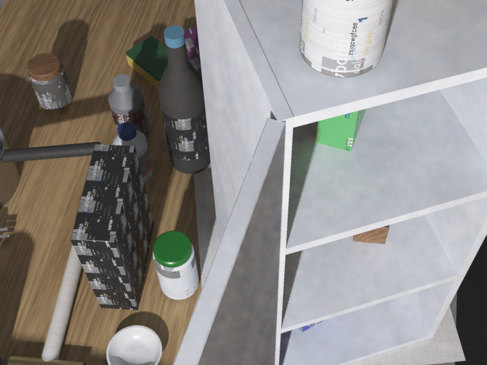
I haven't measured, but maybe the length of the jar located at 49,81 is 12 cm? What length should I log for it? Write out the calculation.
Distance ≈ 129.0 cm
Edges: (40, 53), (58, 109)
Size in pixels = √((58 - 40)² + (109 - 53)²) = 59 px
Focal length ≈ 690 px
Real size = distance · size in pixels / focal length = 129.0 · 59 / 690 = 11.0 cm
